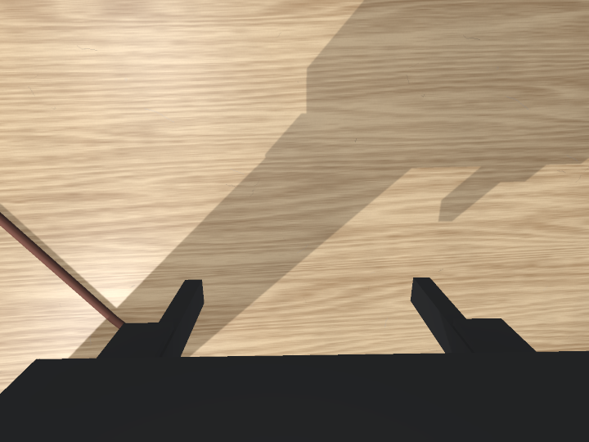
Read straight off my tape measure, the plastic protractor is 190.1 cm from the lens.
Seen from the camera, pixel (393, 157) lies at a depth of 18.7 cm.
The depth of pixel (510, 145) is 18.8 cm.
